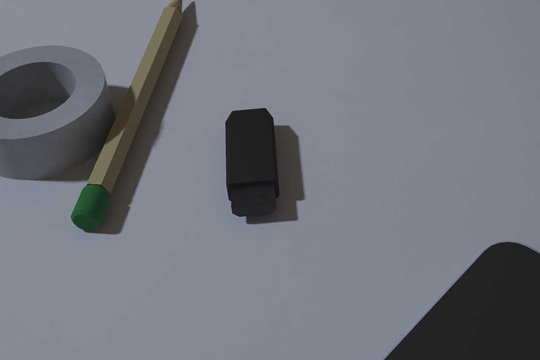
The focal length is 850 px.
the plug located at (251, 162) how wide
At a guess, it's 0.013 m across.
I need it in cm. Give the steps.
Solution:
Depth ≈ 27.9 cm
Opposite edges: (226, 164), (276, 160)
Span in pixels = √((276 - 226)² + (164 - 160)²) = 50 px
Actual span = depth · span in pixels / focal length = 27.9 · 50 / 850 = 1.6 cm
